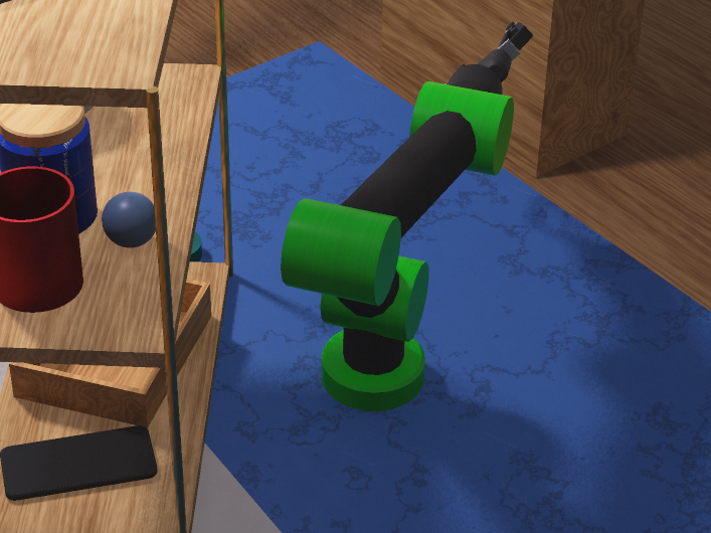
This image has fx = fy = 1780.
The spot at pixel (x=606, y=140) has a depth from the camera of 3.63 meters.
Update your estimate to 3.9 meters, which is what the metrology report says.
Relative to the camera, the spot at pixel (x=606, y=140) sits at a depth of 3.9 meters.
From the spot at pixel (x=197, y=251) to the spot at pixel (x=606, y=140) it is 1.82 meters.
